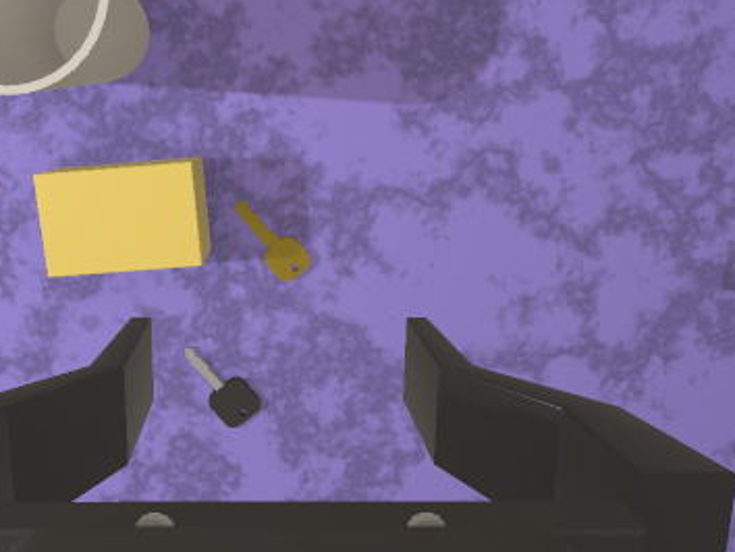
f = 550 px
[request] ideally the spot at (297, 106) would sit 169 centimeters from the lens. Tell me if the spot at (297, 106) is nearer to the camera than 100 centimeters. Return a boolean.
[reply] True
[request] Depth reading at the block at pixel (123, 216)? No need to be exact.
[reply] 24 centimeters
